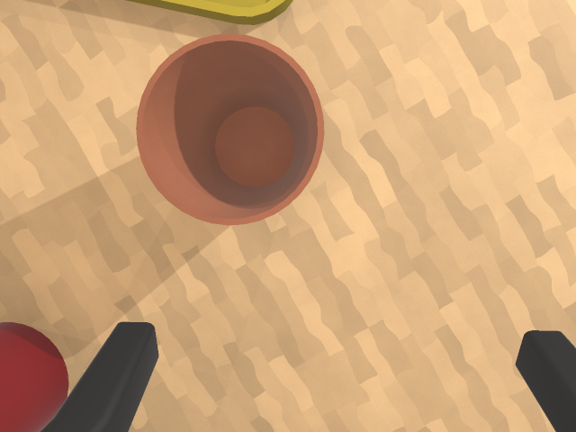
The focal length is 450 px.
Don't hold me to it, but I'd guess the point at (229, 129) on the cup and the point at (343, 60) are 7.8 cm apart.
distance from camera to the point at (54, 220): 32.1 cm
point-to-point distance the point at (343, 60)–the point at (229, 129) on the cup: 9 cm
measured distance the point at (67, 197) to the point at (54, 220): 1.9 cm
